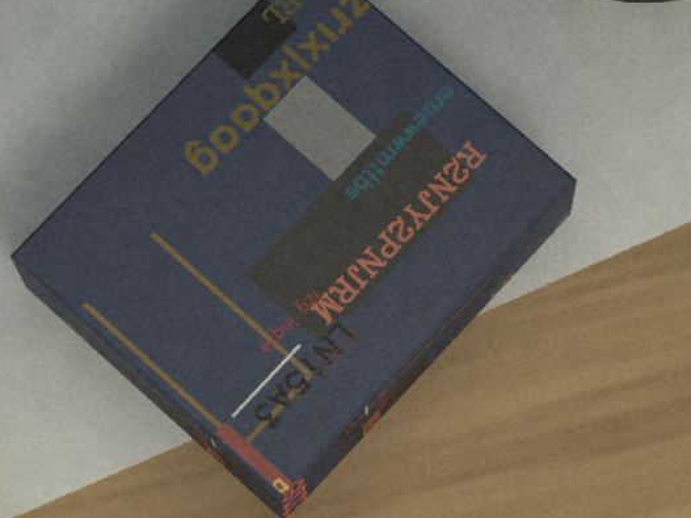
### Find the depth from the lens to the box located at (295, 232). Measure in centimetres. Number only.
55.7

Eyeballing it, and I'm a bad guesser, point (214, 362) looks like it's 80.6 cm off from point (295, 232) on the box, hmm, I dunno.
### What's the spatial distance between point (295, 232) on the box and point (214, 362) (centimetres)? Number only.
3

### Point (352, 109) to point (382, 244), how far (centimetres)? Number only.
2.8

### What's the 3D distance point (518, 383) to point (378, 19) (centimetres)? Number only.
7.7

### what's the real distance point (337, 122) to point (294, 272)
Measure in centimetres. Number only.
3.1

